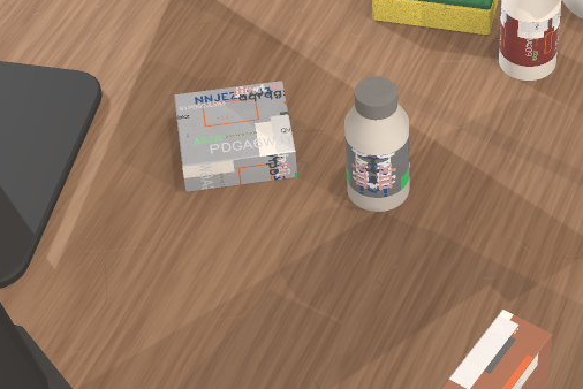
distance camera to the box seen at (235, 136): 47 in.
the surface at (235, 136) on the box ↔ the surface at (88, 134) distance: 4.9 in.
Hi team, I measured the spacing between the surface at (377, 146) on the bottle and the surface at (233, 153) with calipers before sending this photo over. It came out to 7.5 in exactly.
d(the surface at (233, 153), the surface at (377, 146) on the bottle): 7.5 in.
